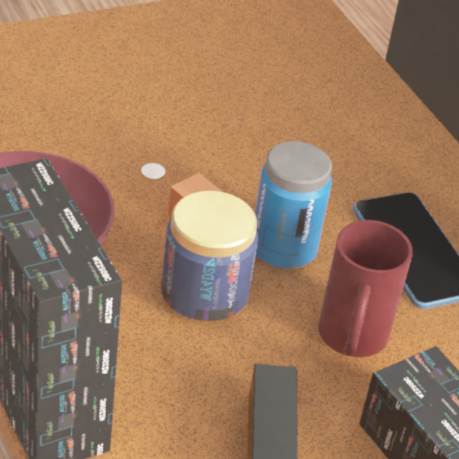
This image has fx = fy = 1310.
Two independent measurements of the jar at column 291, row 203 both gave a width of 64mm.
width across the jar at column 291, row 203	64mm
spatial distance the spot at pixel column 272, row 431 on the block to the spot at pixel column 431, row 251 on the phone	323mm
